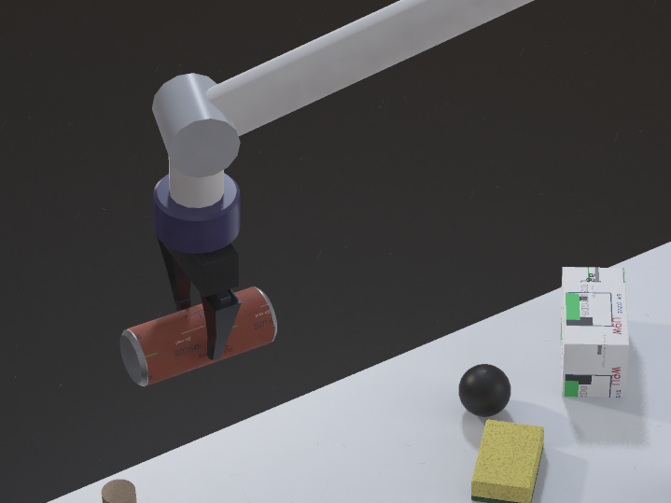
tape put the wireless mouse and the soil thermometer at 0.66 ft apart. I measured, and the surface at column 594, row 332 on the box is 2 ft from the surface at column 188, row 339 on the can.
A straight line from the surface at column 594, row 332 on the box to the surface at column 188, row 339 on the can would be 2 ft long.
